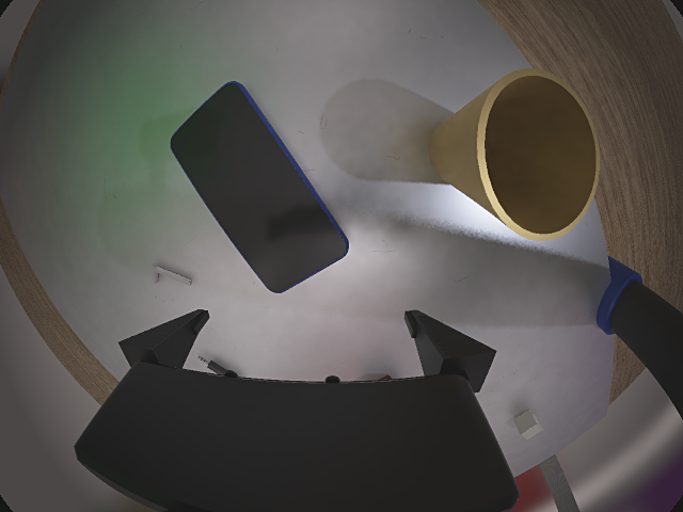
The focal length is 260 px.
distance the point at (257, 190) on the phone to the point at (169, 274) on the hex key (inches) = 4.8
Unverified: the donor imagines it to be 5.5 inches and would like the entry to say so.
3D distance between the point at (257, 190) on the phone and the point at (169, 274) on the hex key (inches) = 4.8
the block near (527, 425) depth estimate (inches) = 9.9
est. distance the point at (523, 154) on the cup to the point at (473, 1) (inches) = 5.3
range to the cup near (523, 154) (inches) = 4.7
